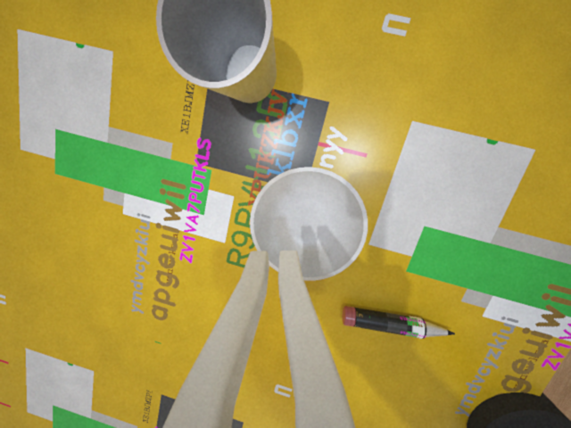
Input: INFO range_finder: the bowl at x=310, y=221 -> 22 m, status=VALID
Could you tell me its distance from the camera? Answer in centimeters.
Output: That 22 m doesn't fit this picture. I'd estimate 21.6 cm.
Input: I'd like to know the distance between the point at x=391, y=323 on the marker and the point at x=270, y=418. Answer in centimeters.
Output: 19.3 cm.
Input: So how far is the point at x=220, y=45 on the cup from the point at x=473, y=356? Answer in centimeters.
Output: 36 cm.
